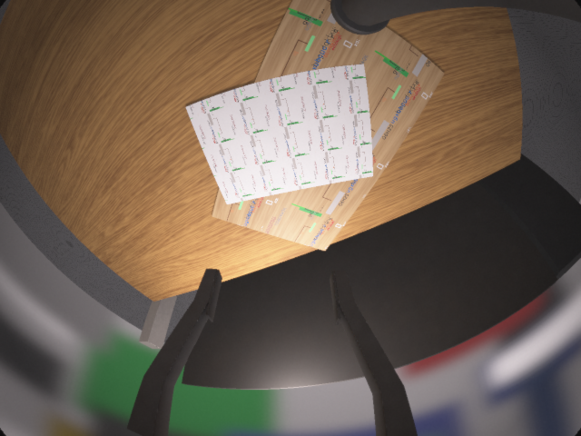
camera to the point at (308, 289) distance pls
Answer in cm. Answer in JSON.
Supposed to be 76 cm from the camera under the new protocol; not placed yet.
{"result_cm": 74.7}
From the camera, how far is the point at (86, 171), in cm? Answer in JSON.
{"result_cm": 37.1}
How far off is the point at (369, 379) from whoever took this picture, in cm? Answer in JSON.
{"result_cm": 8.4}
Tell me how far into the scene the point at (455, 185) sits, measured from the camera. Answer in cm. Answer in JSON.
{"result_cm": 41.9}
